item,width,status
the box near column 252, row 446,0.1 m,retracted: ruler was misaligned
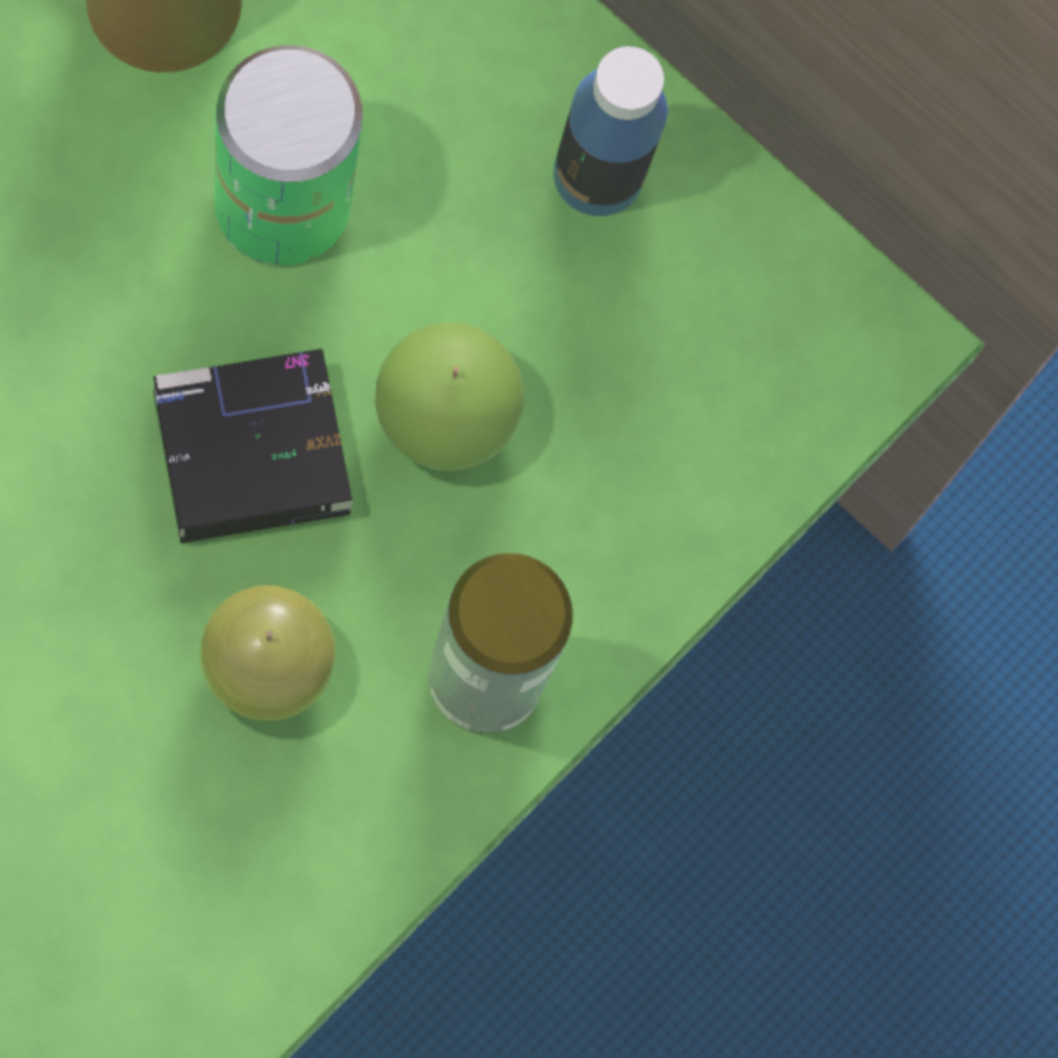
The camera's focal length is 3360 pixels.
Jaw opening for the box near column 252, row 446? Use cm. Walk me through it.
Depth ≈ 155.6 cm
Edges: (164, 460), (338, 431)
Apparent size = √((338 − 164)² + (460 − 431)²) = 176 px
Real size = depth × apparent size / focal length = 155.6 × 176 / 3360 = 8.2 cm
